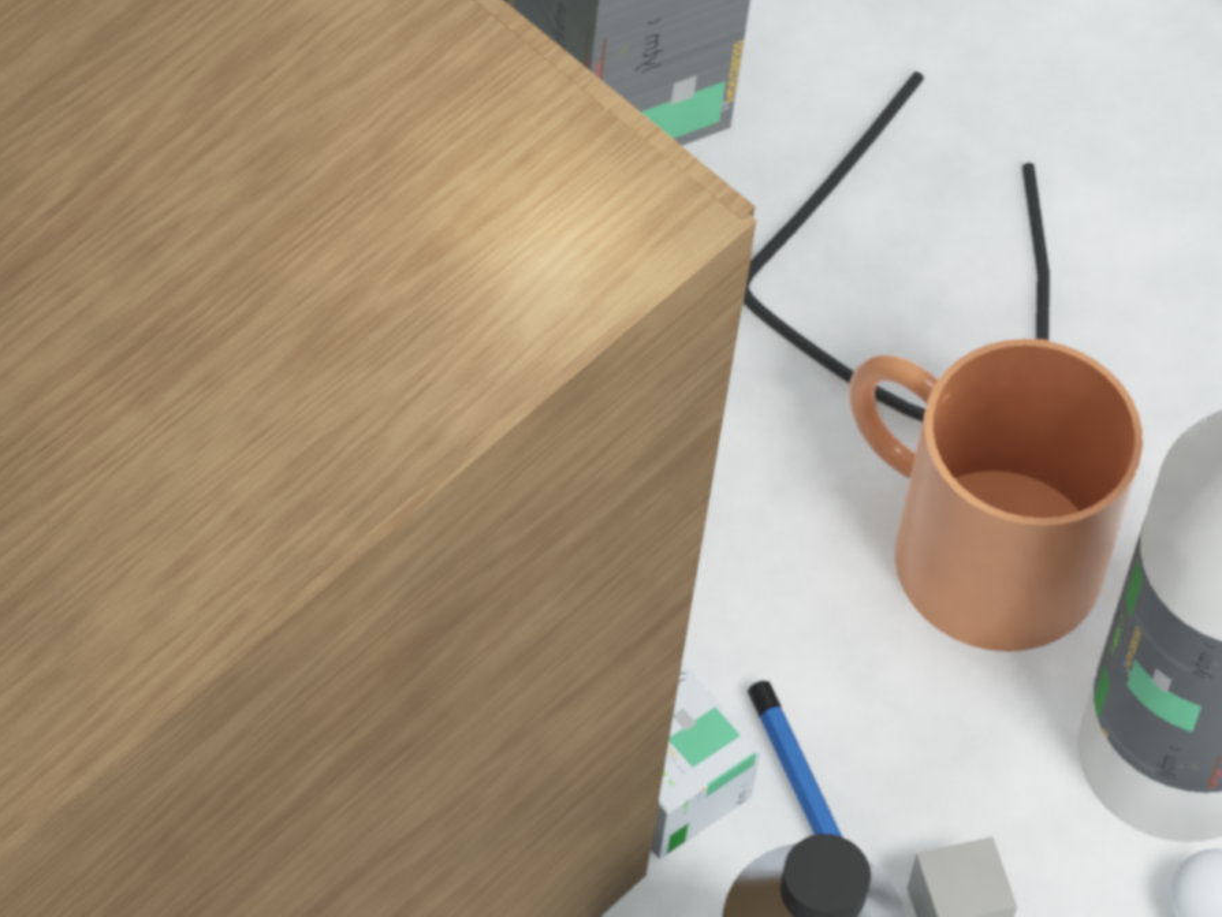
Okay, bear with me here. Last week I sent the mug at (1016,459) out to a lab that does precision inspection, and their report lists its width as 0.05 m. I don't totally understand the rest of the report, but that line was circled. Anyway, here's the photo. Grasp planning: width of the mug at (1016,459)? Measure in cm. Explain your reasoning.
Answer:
Physical size = 5.0 cm, as given
So the width is 5.0 cm.
